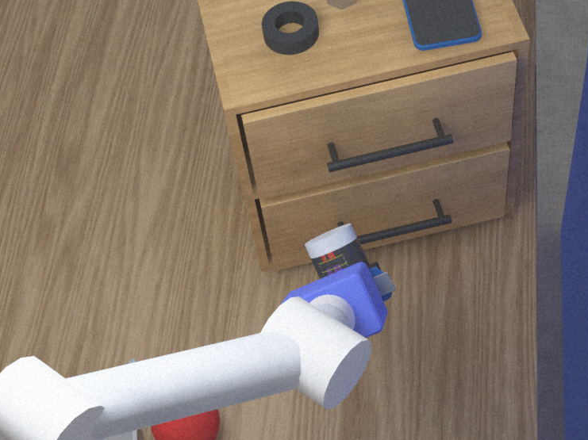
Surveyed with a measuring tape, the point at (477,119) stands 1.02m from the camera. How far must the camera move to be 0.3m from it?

0.72m

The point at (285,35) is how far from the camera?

0.97m

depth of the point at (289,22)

1m

